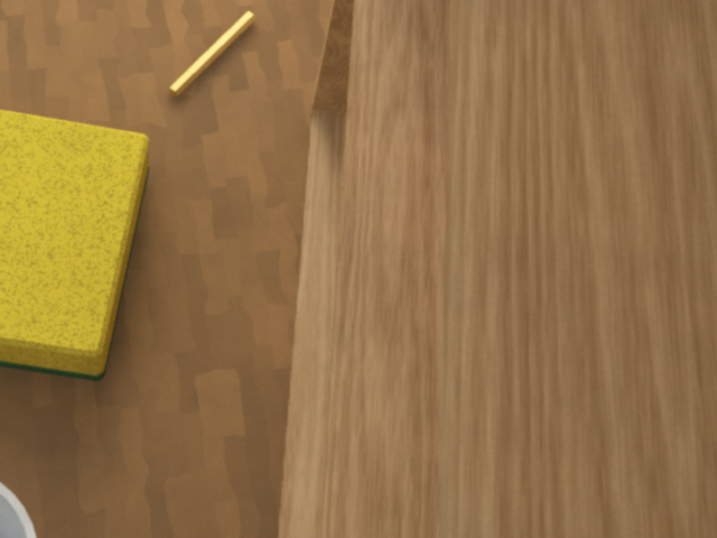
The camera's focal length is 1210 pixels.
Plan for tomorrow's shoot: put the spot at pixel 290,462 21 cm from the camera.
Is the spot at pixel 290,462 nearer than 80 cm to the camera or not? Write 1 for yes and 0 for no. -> 1
